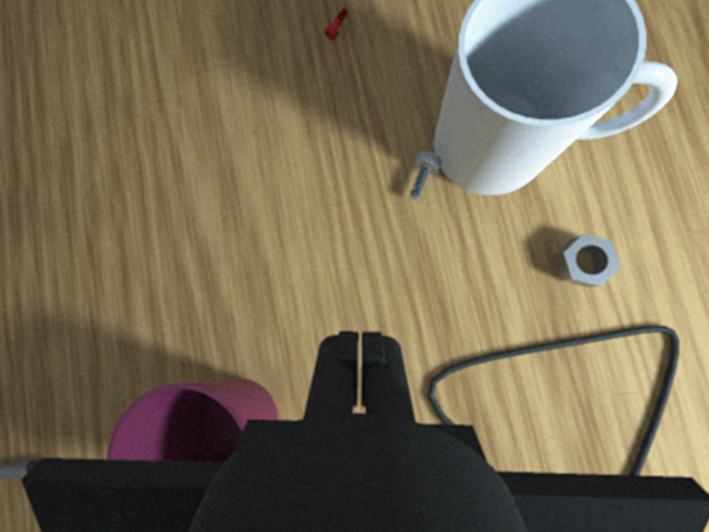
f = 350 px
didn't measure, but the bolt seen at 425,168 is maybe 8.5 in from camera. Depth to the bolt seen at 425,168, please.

The z-distance from the camera to the bolt seen at 425,168 is 10.5 in.

